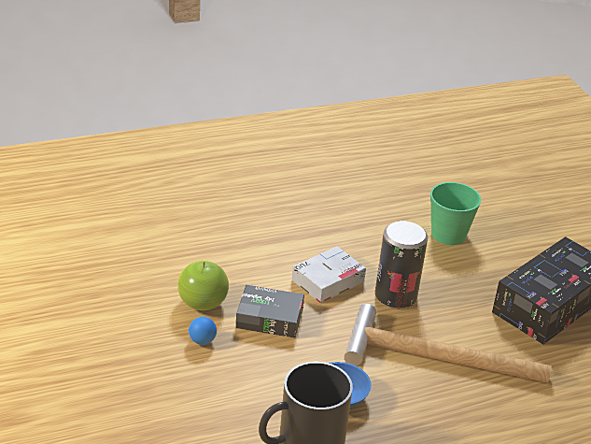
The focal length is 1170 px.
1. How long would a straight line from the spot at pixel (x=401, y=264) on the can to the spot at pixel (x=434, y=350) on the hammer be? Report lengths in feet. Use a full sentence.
Going straight from the spot at pixel (x=401, y=264) on the can to the spot at pixel (x=434, y=350) on the hammer covers 0.4 ft.
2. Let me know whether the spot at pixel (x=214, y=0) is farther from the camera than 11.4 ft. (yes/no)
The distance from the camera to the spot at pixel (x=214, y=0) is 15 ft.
Yes.
